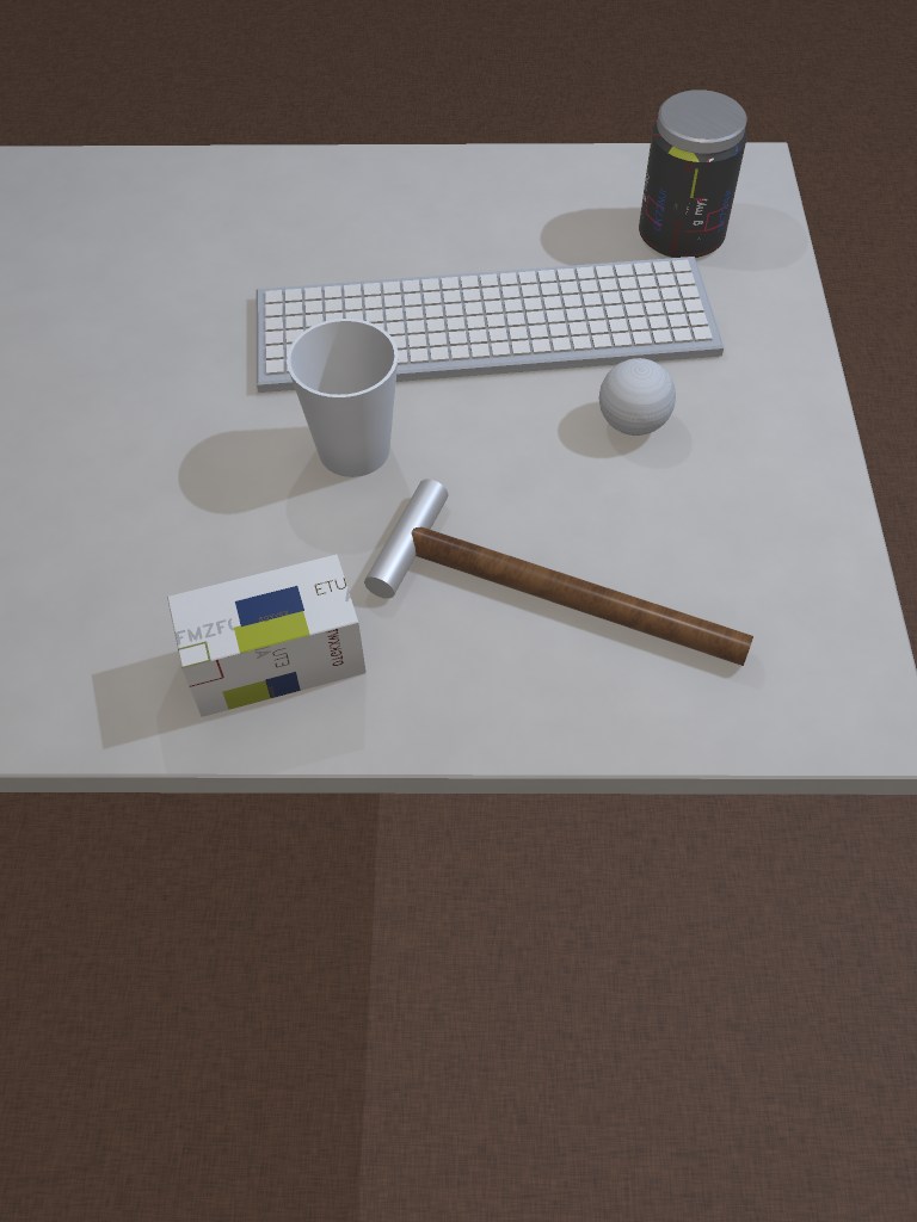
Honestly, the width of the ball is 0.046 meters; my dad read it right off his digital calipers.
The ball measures 0.046 meters across.
